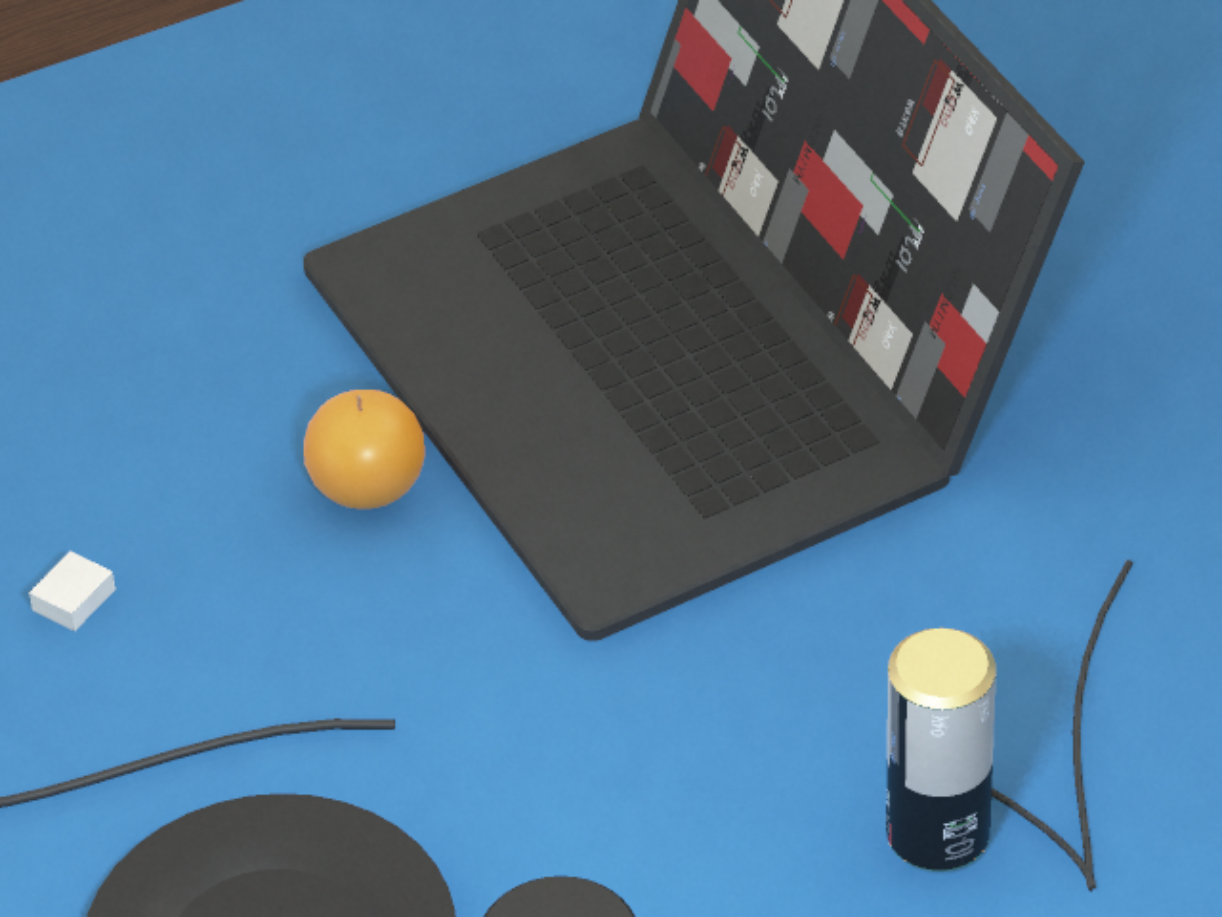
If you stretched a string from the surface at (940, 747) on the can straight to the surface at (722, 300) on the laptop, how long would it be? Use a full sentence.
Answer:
Measured in 3D, the distance from the surface at (940, 747) on the can to the surface at (722, 300) on the laptop is 0.43 metres.
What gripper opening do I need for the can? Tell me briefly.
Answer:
Edge to edge, the can spans 0.05 metres.
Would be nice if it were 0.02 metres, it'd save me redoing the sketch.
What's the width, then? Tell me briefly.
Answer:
For the can, the width is 0.05 metres.
